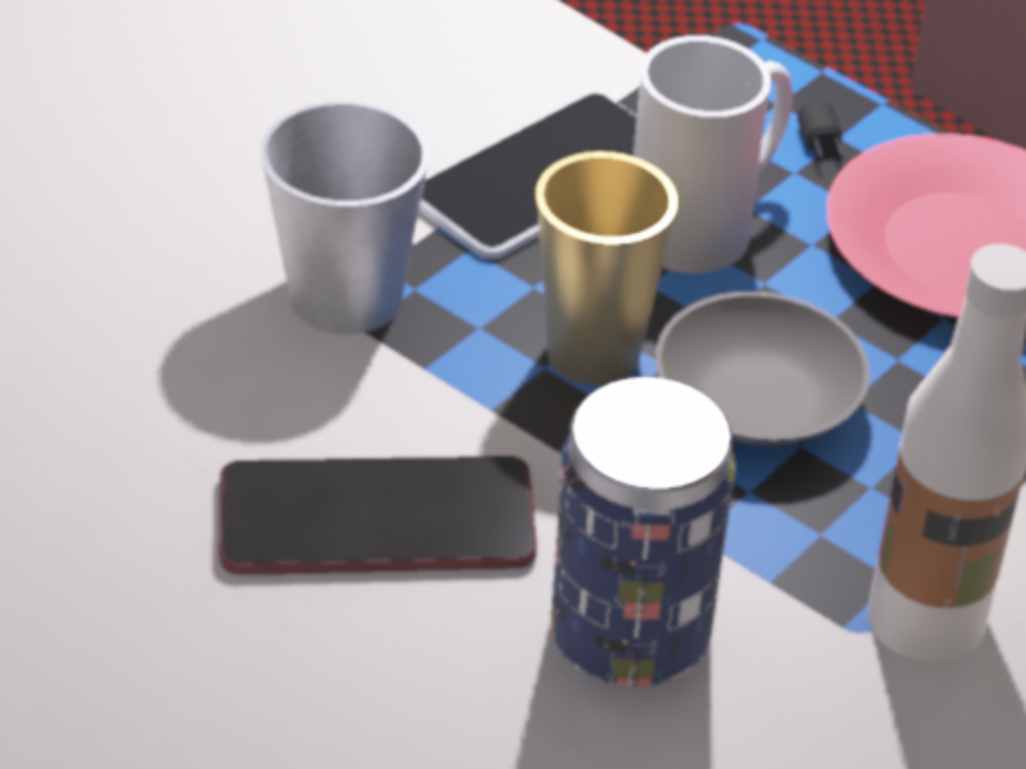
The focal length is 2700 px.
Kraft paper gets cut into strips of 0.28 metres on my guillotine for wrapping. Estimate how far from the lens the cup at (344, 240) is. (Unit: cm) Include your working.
Real size ≈ 12.2 cm
Opposite edges: (344, 100), (344, 333)
Size in pixels = 333 − 100 = 233 px
Distance = focal length × real size ÷ size in pixels = 2700 × 12.2 ÷ 233 = 141.4 cm
